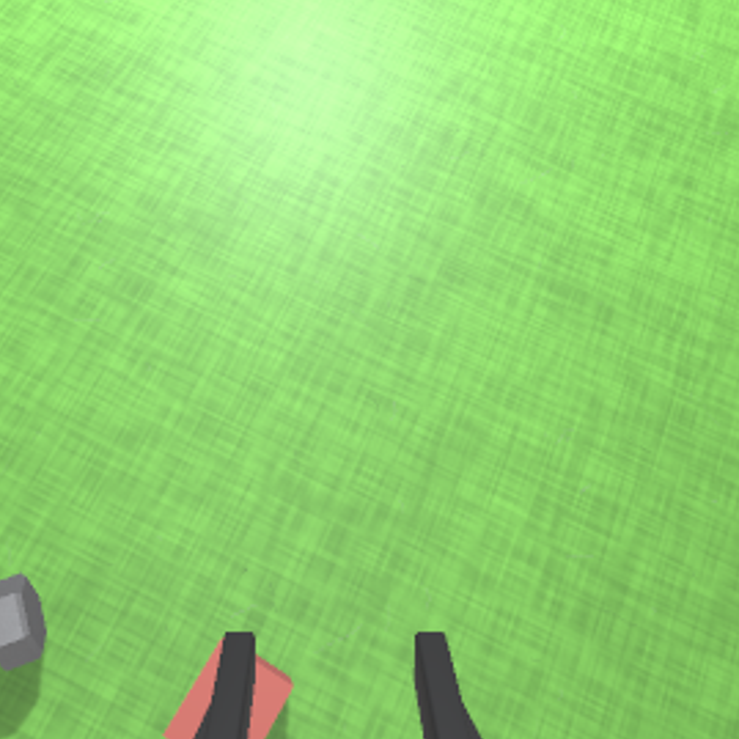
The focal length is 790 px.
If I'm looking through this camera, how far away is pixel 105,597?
Pixel 105,597 sits about 0.288 m away.

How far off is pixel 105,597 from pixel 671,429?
roughly 0.23 m

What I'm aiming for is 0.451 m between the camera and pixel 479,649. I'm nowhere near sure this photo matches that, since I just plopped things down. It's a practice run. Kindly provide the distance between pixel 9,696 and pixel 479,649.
About 0.165 m apart.

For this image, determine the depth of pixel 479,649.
It's 0.299 m away.

